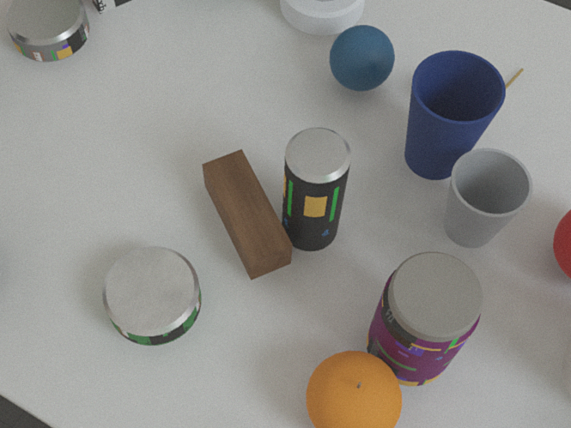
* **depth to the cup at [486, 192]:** 0.705 m.
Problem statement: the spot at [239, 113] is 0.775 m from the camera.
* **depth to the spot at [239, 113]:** 0.775 m.
